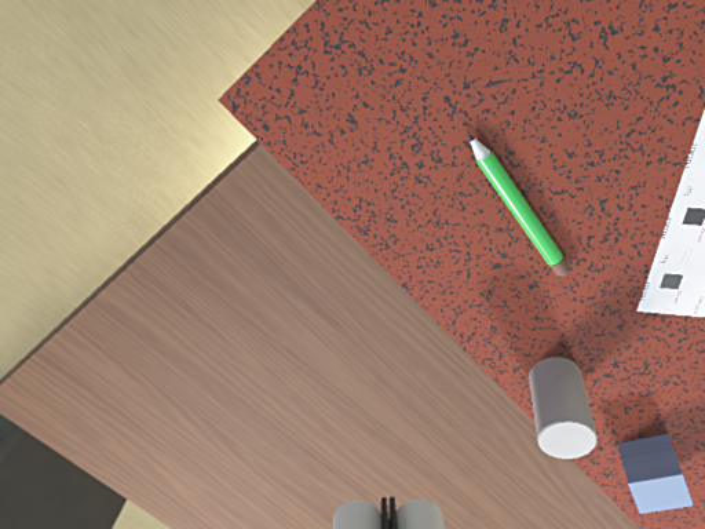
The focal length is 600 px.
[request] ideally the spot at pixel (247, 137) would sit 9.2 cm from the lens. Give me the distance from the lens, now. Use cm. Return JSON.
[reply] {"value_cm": 117.9}
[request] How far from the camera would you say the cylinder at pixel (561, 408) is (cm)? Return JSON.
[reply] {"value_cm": 41.8}
